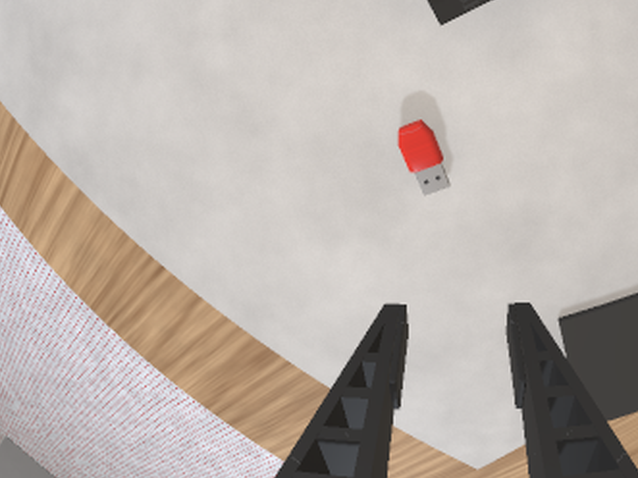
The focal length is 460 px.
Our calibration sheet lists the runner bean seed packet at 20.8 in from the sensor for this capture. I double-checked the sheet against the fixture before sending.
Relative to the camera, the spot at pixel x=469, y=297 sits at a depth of 8.7 in.
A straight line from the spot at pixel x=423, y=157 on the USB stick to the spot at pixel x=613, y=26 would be 3.9 in long.
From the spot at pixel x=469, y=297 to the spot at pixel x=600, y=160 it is 3.7 in.
